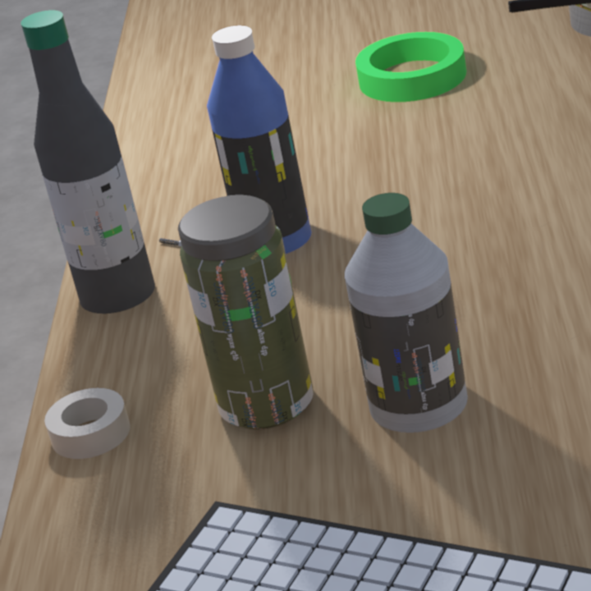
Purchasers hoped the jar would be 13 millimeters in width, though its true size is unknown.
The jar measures 65 millimeters across.
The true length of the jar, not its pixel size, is 157 millimeters.
